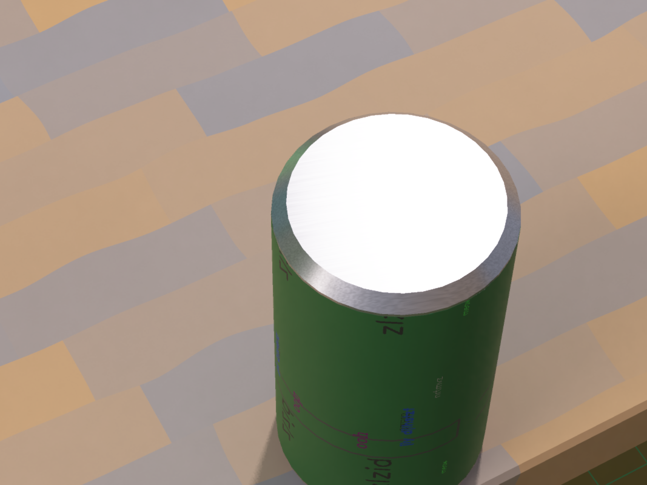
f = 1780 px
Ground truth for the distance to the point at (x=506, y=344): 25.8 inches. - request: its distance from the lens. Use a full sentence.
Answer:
The range from the camera to the point at (x=506, y=344) is 25.8 inches.
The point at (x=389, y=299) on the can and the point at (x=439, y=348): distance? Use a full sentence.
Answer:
As the crow flies, the point at (x=389, y=299) on the can to the point at (x=439, y=348) is 1.2 inches.
